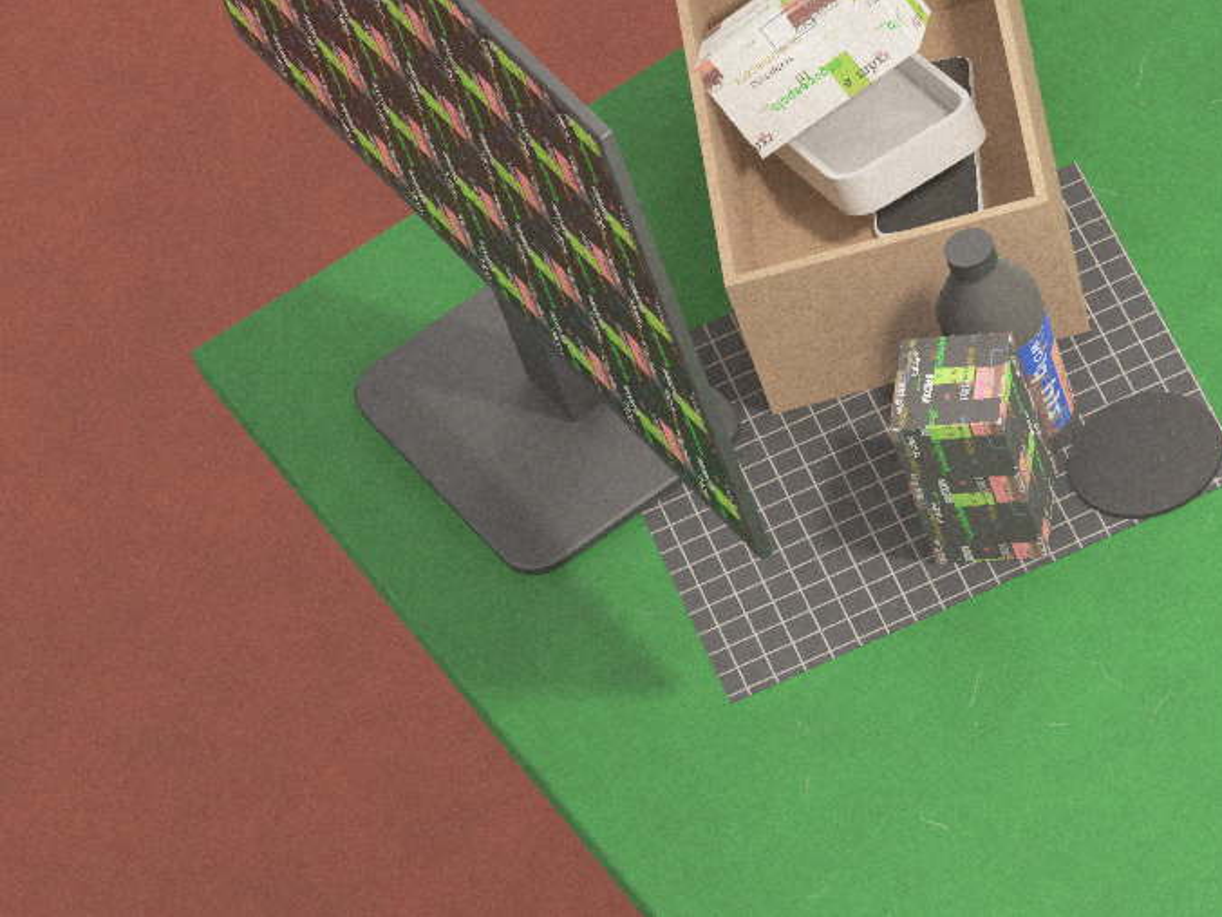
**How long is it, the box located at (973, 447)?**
~0.14 m

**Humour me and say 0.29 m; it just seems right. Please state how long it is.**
~0.14 m

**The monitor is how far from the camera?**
~4.78 m

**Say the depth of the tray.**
~5.1 m

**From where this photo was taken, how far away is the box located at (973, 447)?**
~4.83 m

